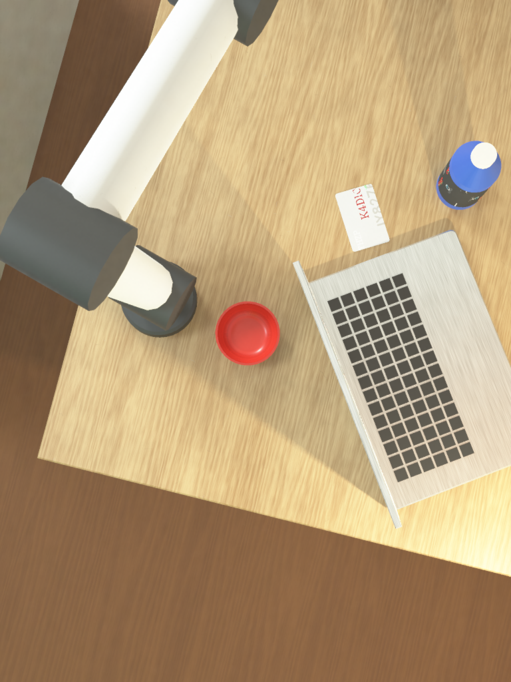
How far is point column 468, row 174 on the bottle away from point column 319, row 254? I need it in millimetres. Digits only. 235
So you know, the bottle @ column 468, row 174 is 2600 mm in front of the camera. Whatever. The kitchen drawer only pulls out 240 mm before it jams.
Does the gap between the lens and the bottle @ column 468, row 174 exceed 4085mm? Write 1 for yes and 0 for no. 0
